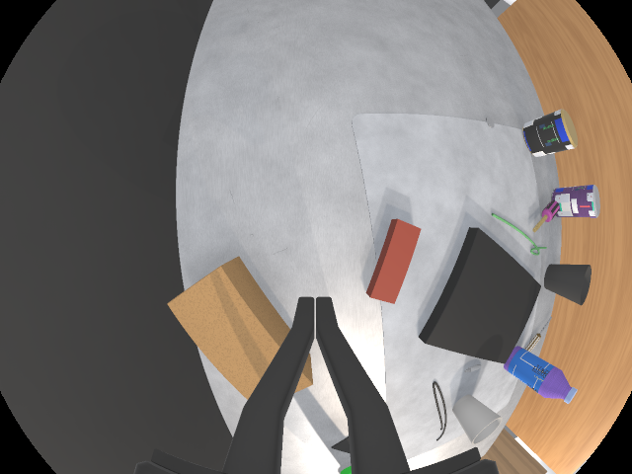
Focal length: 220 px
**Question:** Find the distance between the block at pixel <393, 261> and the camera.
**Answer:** 234 mm.

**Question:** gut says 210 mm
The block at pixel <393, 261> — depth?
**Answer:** 234 mm.

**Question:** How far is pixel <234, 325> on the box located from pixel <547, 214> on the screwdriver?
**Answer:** 548 mm.

